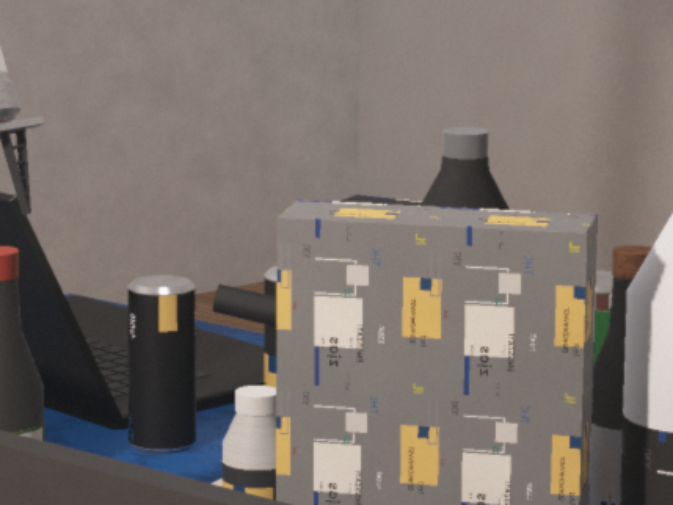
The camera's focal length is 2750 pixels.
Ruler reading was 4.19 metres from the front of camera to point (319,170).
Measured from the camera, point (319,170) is 4.19 metres away.
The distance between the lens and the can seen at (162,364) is 1.57 metres.
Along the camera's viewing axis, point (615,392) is 1.33 metres out.
